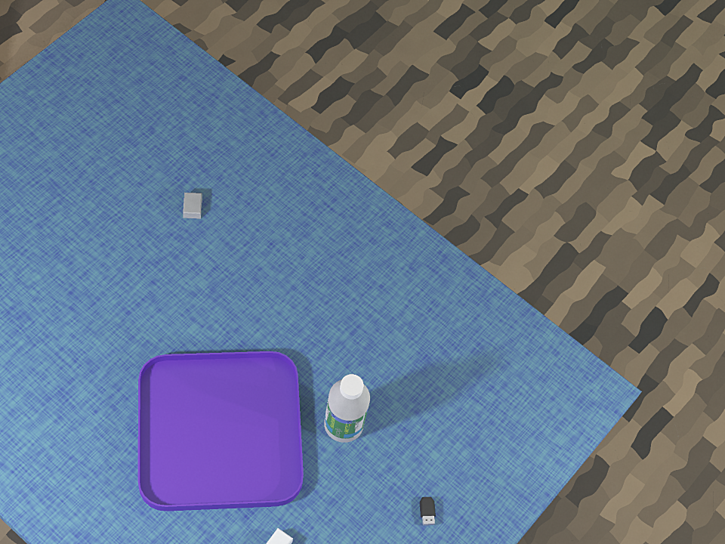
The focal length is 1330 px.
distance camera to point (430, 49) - 3.23 m
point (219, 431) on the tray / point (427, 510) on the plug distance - 0.31 m
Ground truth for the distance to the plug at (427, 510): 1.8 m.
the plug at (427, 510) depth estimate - 1.8 m
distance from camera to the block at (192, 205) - 1.98 m
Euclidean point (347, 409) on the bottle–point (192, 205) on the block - 0.43 m
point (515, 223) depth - 3.03 m
